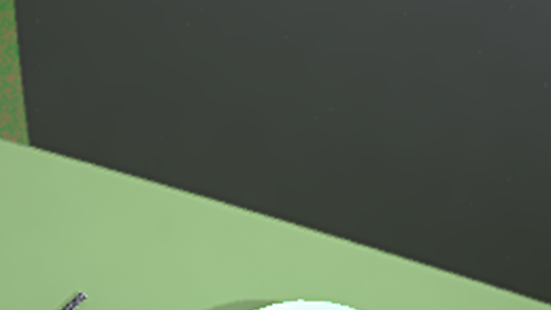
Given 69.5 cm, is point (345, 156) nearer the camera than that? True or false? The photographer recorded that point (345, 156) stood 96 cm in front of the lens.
false

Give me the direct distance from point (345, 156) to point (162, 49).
It comes to 35.5 cm.

